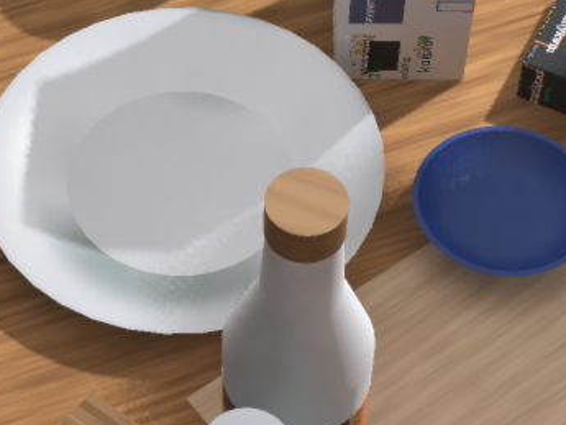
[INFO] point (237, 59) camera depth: 40 in
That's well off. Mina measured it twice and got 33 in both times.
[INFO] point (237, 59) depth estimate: 33 in
